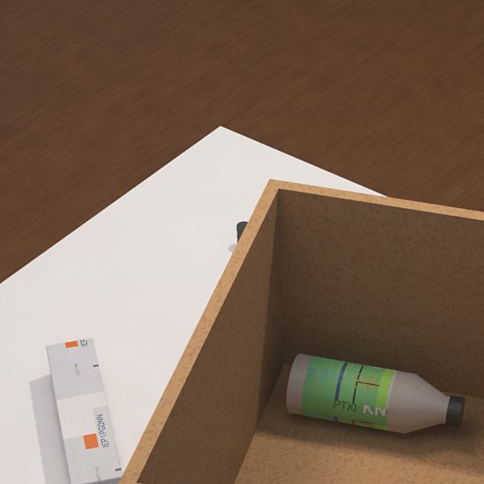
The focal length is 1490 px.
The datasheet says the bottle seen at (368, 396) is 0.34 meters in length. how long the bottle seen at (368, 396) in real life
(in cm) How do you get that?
Physical span = 34.0 cm (given)
Answer: 34.0 cm
